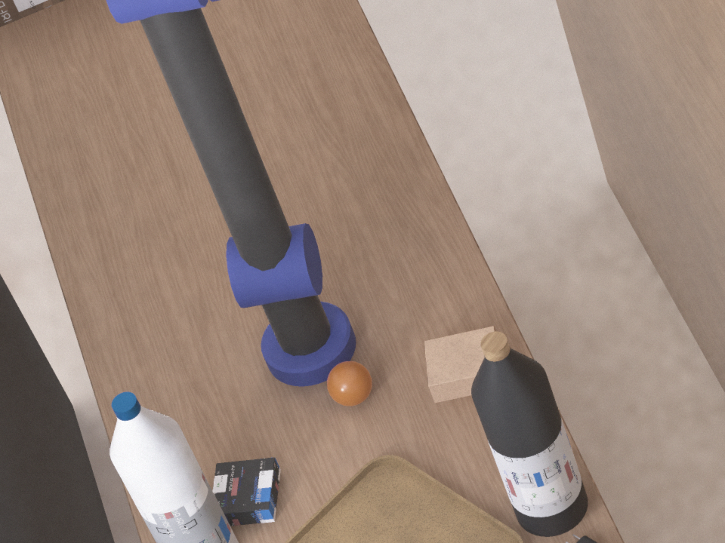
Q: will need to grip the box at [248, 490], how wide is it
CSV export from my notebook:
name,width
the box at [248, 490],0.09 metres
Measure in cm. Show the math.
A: Actual span = 9.0 cm (from the question)
So the width is 9.0 cm.
